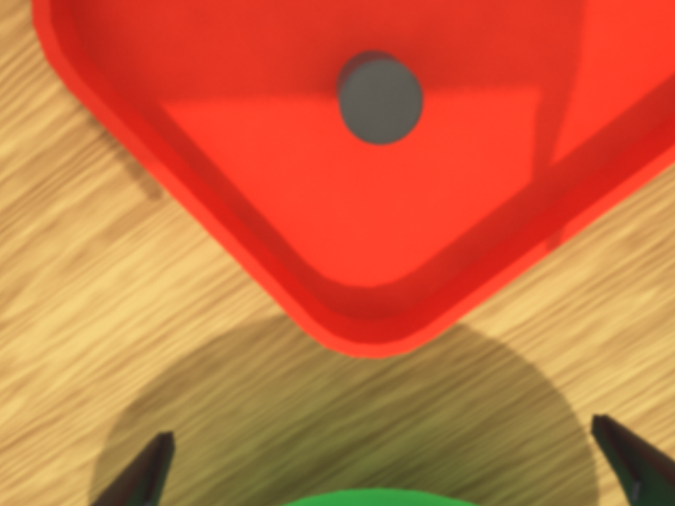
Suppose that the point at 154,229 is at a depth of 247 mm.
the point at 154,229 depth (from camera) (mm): 247
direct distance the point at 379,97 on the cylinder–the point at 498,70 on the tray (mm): 53
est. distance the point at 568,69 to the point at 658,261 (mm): 85
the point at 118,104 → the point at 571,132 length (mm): 152
